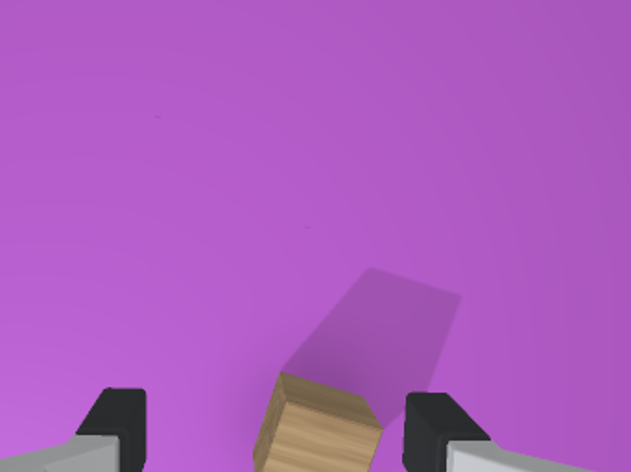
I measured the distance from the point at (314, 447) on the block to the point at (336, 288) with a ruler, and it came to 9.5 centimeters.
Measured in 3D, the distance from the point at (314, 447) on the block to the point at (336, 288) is 9.5 centimeters.
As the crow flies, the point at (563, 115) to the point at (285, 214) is 17.1 centimeters.
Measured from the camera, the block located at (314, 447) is 32.3 centimeters away.
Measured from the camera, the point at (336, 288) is 37.3 centimeters away.
